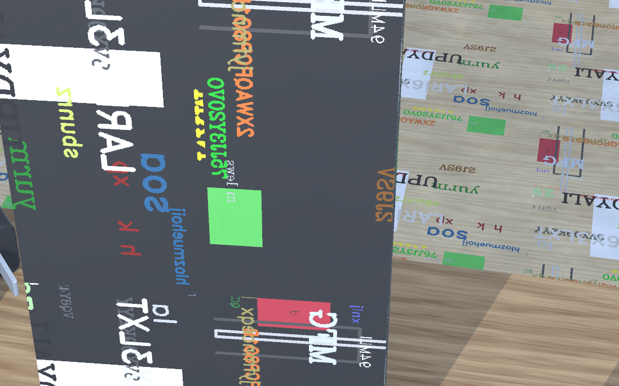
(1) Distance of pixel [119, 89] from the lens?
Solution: The distance between the lens and pixel [119, 89] is 35.9 cm.
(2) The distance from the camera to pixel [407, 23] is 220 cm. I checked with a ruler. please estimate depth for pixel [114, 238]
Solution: The camera sees pixel [114, 238] at a depth of 41.9 cm.
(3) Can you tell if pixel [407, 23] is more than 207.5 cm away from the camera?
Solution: yes
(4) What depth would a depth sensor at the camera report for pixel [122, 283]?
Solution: Measured from the camera, pixel [122, 283] is 42.9 cm away.
